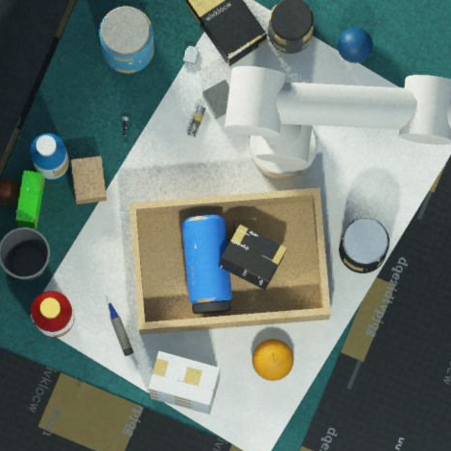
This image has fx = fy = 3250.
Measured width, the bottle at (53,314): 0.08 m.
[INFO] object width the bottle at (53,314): 0.08 m
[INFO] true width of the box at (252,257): 0.11 m
